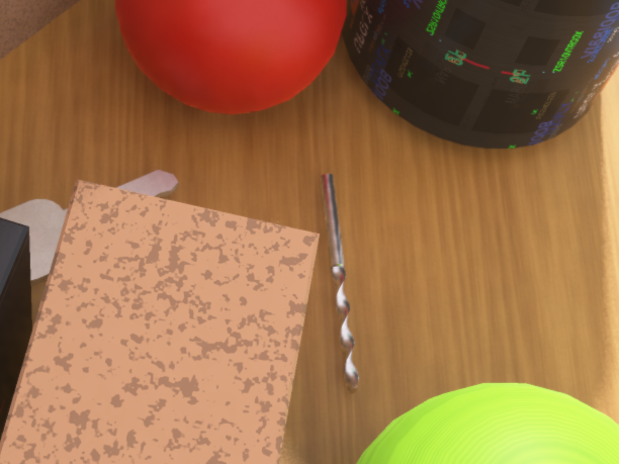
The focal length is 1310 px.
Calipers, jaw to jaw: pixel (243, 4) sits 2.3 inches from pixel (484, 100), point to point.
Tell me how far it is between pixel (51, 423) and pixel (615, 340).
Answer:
approx. 5.4 inches
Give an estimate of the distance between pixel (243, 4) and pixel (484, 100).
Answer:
2.3 inches
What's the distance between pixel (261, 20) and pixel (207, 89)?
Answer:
approx. 0.8 inches
